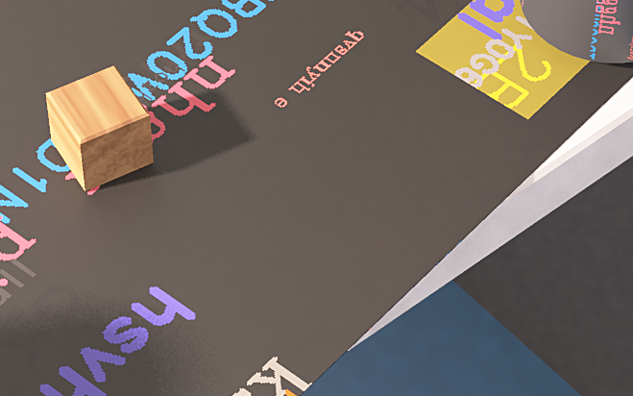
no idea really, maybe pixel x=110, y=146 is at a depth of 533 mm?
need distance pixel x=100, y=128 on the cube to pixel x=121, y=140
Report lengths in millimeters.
11
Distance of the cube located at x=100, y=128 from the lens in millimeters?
867
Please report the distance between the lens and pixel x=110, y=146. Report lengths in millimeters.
873
